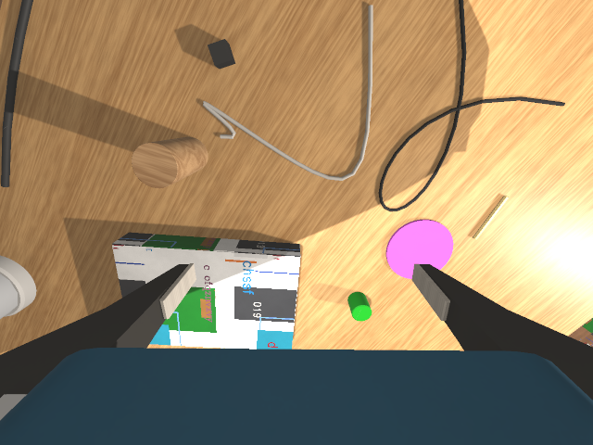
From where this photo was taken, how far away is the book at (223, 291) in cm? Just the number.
33.5
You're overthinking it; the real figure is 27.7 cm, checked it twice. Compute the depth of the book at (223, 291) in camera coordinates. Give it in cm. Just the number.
27.7
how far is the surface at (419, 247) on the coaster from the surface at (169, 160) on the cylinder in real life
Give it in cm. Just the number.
25.7
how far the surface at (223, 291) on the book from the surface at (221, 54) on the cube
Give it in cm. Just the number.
21.9
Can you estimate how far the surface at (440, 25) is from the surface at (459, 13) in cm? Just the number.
1.6
